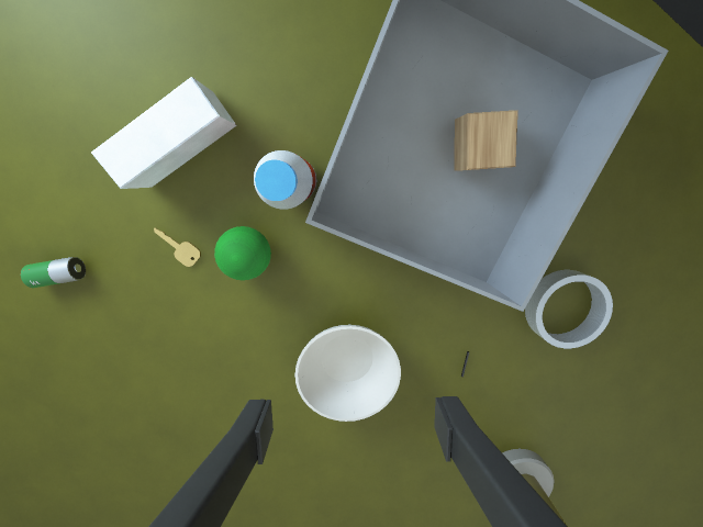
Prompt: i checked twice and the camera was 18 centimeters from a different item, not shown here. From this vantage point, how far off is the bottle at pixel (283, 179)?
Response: 26.2 centimeters.

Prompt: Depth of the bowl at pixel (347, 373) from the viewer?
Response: 43.8 centimeters.

